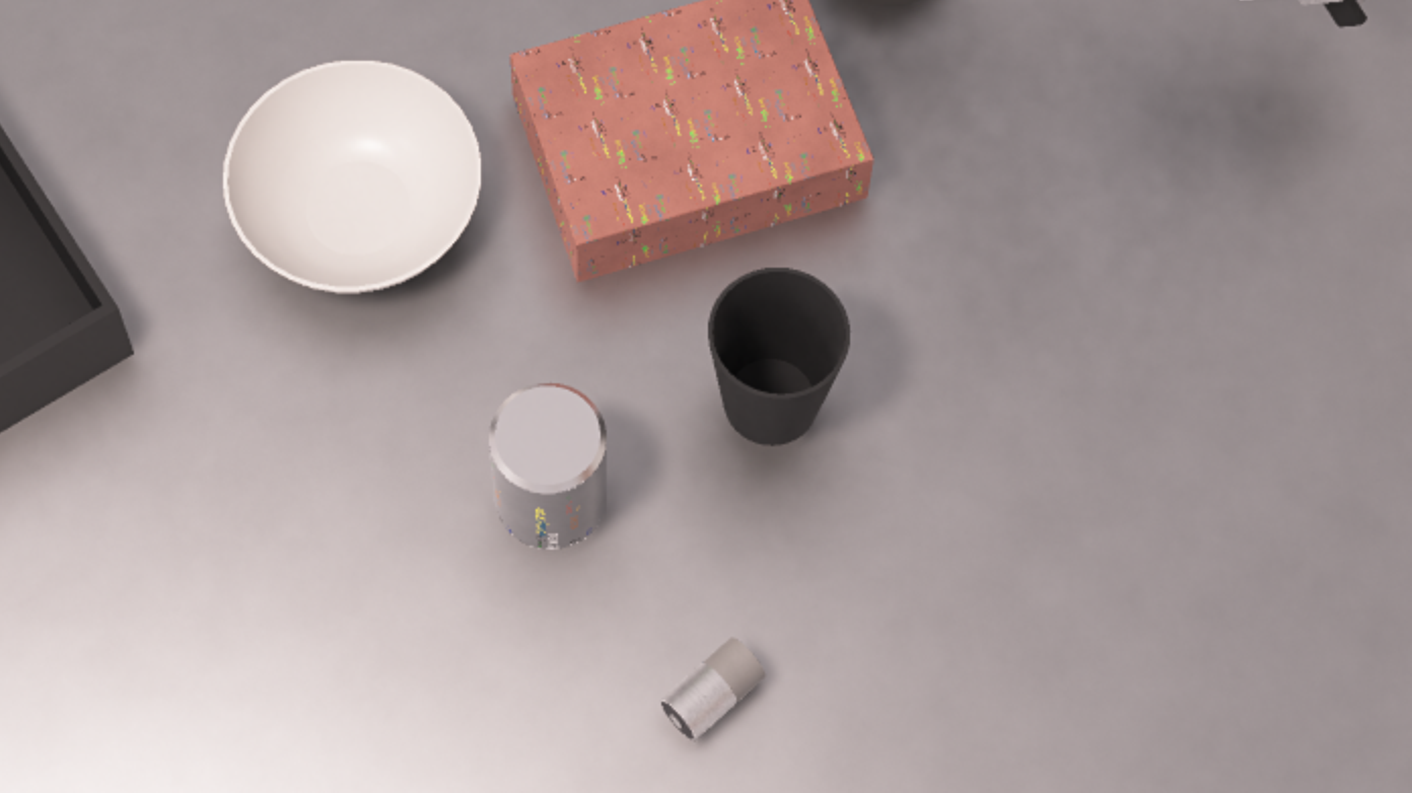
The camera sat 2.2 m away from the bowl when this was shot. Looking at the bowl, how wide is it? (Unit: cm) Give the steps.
Depth ≈ 220.0 cm (from the question)
Edge pixels: (224, 176), (479, 176)
Size in pixels = 479 - 224 = 255 px
Focal length ≈ 2990 px
Physical size = depth * size in pixels / focal length = 220.0 * 255 / 2990 = 18.8 cm
